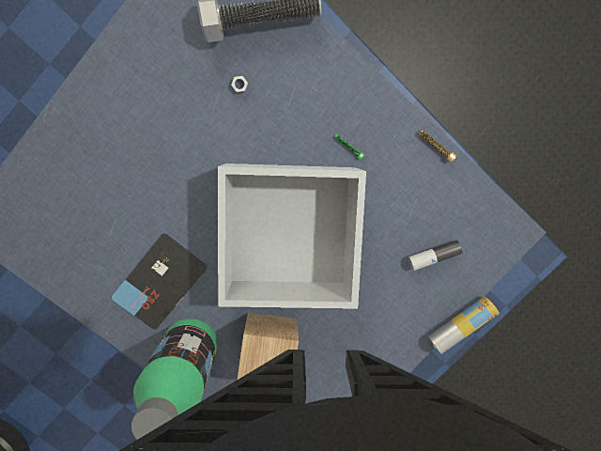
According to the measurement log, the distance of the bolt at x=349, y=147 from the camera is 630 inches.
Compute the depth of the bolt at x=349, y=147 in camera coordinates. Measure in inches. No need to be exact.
630 inches can't be right. It looks like about 16 inches.
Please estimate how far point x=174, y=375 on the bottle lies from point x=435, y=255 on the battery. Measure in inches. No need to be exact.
10 inches
